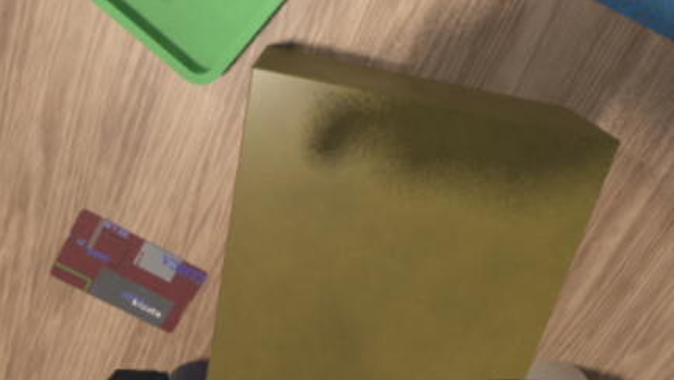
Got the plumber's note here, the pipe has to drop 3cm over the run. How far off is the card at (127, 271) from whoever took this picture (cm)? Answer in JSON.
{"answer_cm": 37.9}

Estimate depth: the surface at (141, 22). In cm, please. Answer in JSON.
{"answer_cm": 31.9}

